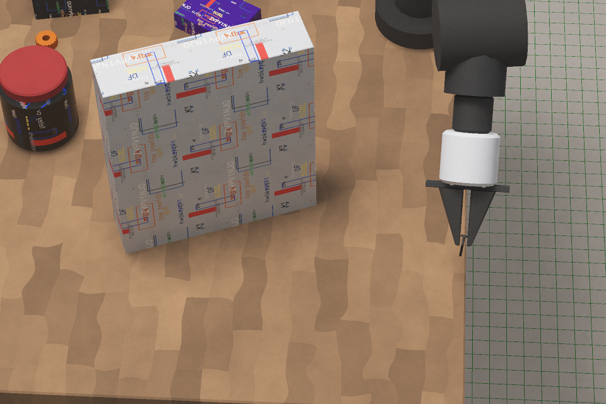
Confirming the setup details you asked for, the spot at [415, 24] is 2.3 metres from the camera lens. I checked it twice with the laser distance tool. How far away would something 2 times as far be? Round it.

4.6 metres

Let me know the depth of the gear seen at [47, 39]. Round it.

Around 2.3 metres

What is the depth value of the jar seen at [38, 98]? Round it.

Around 2.2 metres

